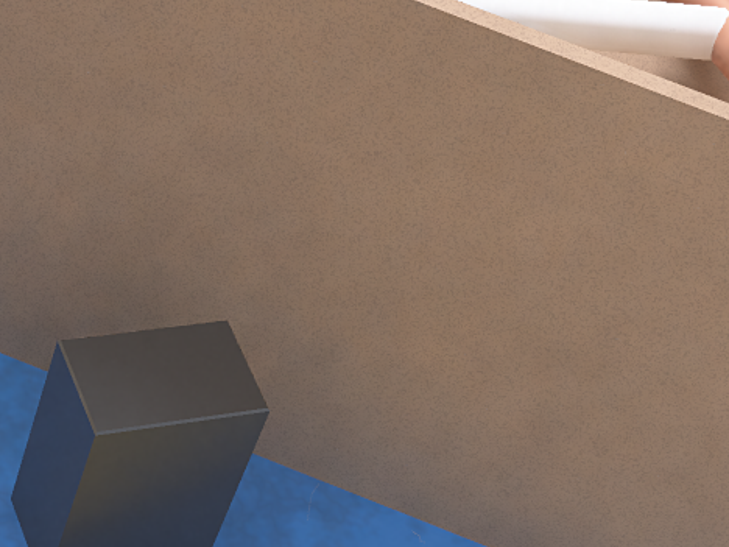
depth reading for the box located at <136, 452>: 67.9 centimeters
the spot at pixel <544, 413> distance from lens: 74.5 centimeters
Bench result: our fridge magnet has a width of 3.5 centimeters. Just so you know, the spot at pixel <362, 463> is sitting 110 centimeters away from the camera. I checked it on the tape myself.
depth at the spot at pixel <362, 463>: 110 centimeters
